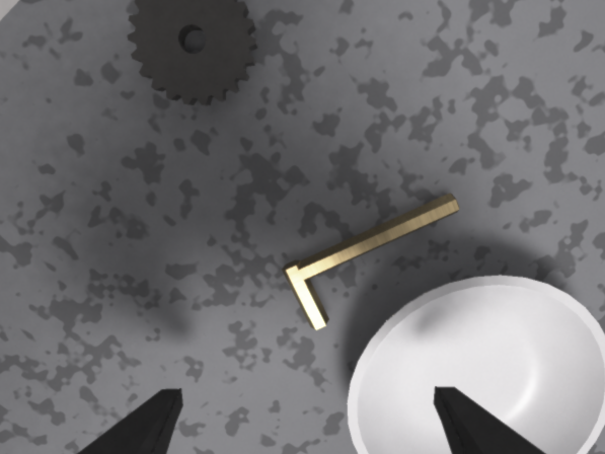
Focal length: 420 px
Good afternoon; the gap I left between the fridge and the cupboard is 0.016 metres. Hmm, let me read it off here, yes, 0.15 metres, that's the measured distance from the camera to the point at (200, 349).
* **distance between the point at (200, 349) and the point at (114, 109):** 0.084 metres
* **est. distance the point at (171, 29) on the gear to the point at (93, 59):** 0.027 metres
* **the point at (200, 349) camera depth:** 0.15 metres
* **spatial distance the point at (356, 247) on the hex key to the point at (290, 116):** 0.046 metres
